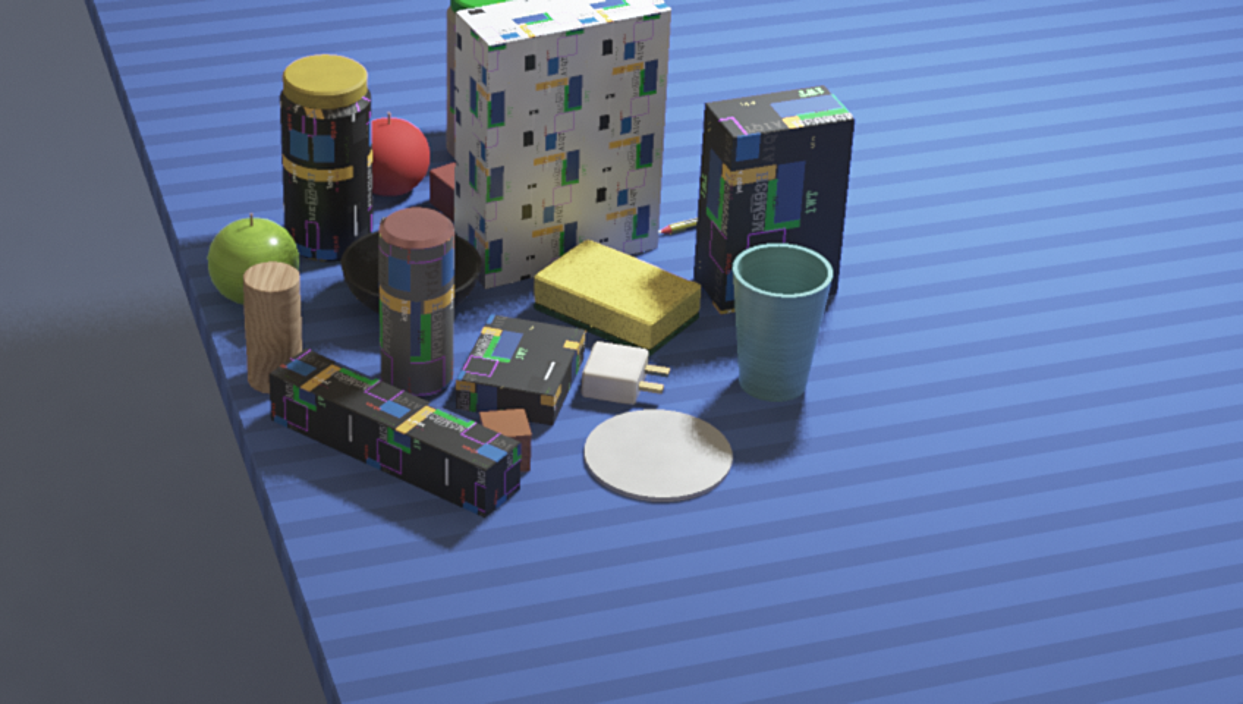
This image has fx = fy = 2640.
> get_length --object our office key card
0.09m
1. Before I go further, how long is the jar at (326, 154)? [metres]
0.16m.
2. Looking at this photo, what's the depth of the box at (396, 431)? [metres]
1.81m.
